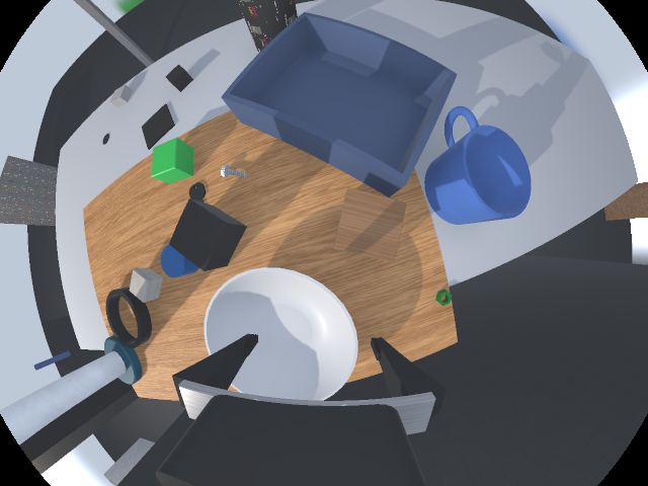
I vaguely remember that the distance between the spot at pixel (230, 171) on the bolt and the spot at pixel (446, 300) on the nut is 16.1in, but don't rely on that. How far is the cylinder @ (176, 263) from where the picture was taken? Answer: About 8.2in from the camera.
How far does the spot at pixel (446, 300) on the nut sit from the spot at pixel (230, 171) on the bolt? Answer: The distance is about 11.2in.
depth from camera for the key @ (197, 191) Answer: Estimated at 9.5in.
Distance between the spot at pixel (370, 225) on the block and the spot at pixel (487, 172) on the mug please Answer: Approximately 6.7in.
